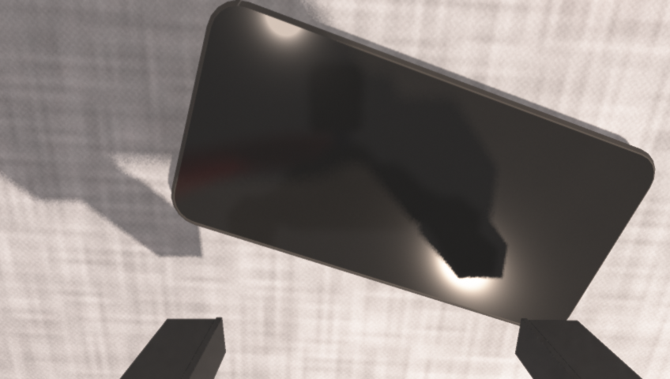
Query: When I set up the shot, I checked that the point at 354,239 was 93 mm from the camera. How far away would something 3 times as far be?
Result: 279 mm
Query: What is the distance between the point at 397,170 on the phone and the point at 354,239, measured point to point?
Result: 24 mm
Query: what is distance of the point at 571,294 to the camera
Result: 98 mm
